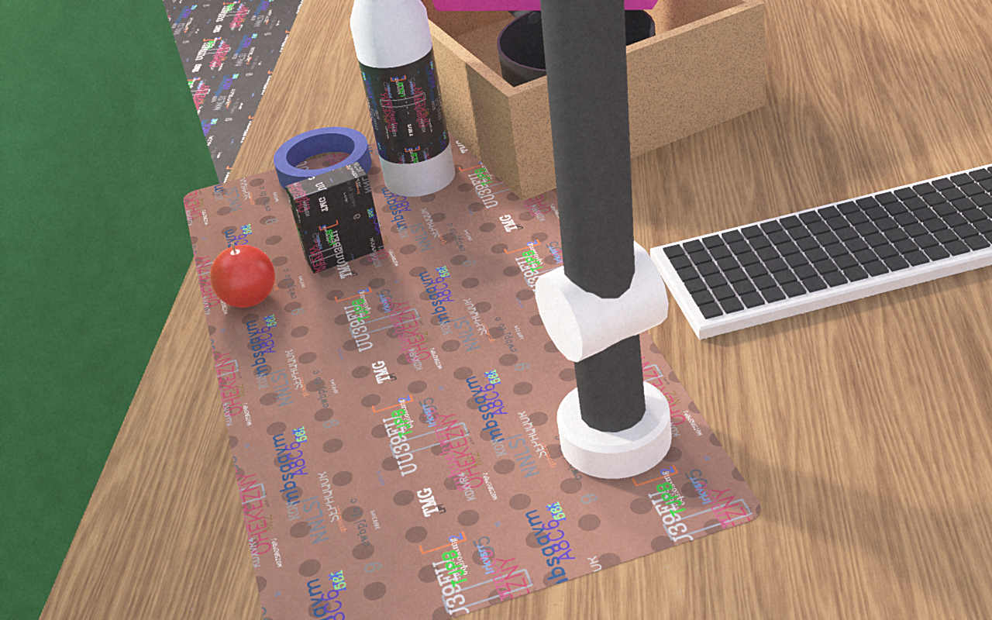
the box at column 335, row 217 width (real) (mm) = 77
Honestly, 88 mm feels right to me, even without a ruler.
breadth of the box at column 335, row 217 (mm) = 77
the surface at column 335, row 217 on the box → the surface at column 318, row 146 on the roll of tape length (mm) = 230
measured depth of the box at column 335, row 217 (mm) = 1236
